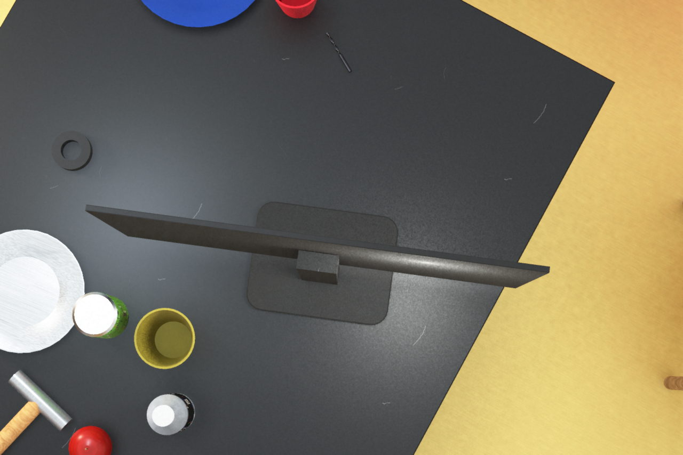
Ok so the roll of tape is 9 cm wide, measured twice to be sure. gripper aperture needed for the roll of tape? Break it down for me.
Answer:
True size ≈ 9.0 cm (as stated)
So the width is 9.0 cm.
